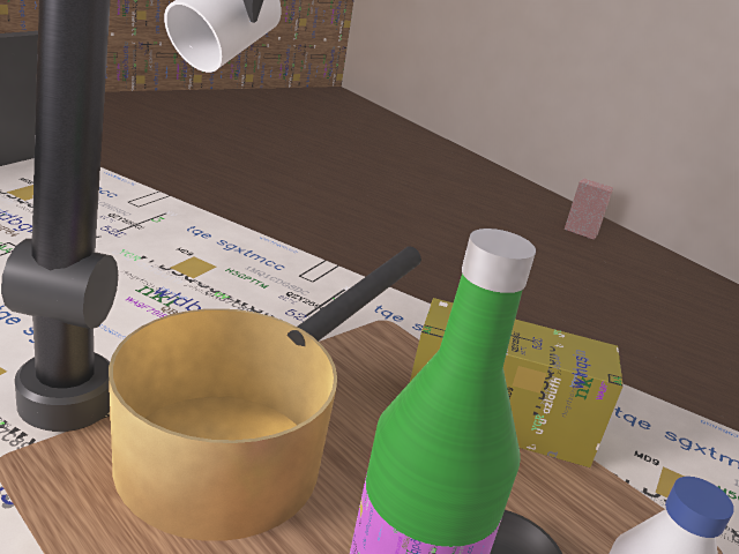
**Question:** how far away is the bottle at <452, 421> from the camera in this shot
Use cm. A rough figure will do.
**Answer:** It's roughly 34 cm from the lens.

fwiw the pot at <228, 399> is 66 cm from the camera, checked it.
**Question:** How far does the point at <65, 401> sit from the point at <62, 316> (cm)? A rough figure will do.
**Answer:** Straight line: 8 cm.

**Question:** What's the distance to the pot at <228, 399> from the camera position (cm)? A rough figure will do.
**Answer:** It's 66 cm away.

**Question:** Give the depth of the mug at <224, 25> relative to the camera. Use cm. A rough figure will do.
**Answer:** The camera is 75 cm from the mug at <224, 25>.

